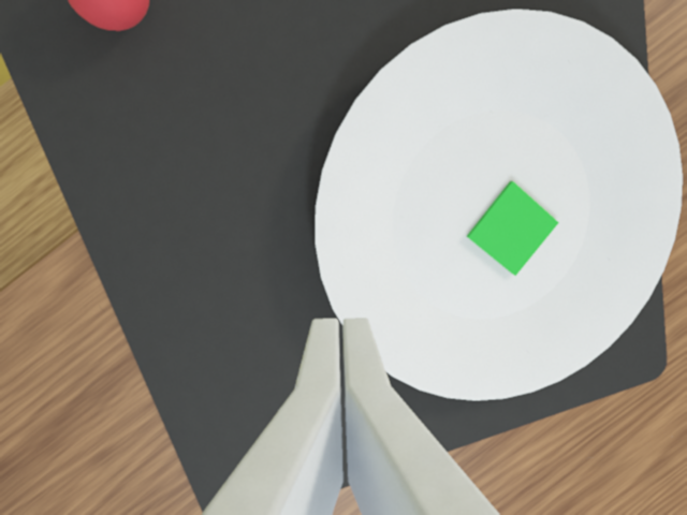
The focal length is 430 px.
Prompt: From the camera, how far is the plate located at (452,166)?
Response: 0.286 meters.

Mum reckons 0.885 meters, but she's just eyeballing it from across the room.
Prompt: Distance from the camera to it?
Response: 0.286 meters.

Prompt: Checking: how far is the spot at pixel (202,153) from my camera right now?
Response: 0.263 meters.

